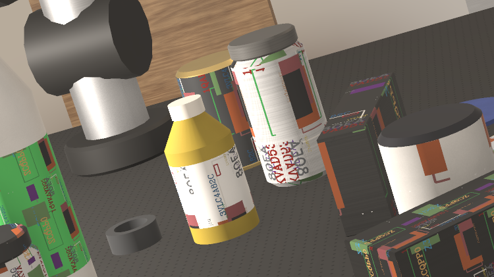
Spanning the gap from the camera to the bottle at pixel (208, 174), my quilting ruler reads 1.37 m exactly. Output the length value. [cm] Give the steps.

Distance: about 137.0 cm (given)
Edge pixels: (183, 98), (230, 238)
Size in the image = sqrt((230 - 183)^2 + (238 - 98)^2) = 148 px
Focal length: about 1600 px
Physical size = distance * size in the image / focal length = 137.0 * 148 / 1600 = 12.7 cm
